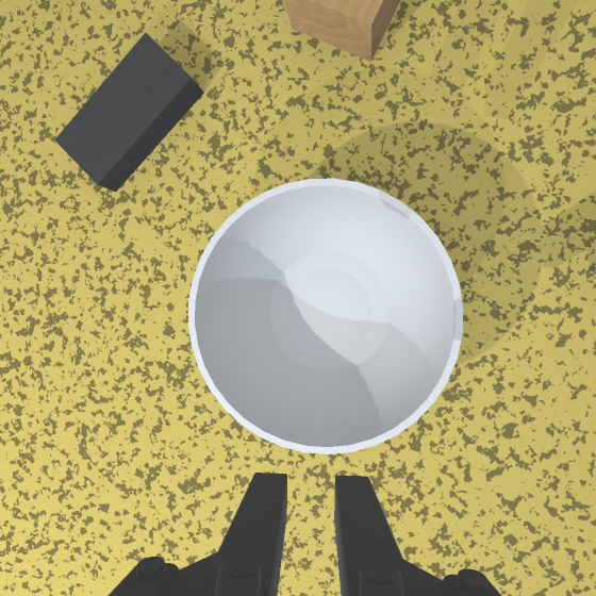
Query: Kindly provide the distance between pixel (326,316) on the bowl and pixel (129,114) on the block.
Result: Around 144 millimetres.
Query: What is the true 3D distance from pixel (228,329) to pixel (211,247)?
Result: Around 45 millimetres.
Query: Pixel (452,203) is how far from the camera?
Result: Around 228 millimetres.
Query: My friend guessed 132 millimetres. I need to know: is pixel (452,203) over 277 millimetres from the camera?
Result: No.
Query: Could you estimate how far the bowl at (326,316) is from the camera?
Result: Around 236 millimetres.
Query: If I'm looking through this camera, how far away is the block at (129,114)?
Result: Around 235 millimetres.
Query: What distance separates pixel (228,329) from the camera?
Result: Around 222 millimetres.
